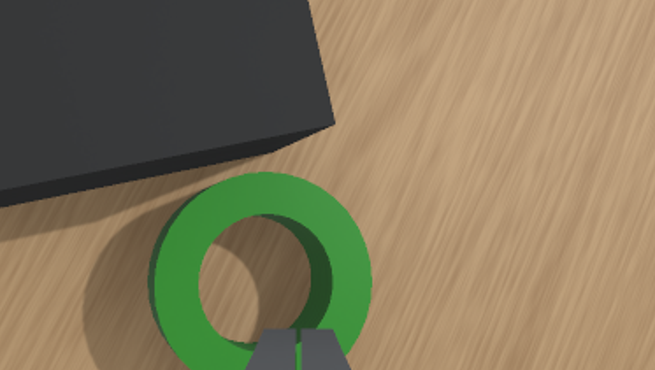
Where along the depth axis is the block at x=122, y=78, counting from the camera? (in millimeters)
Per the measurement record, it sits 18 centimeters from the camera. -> The depth is 180 millimetres.
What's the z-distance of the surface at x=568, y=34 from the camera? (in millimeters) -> The depth is 295 millimetres.
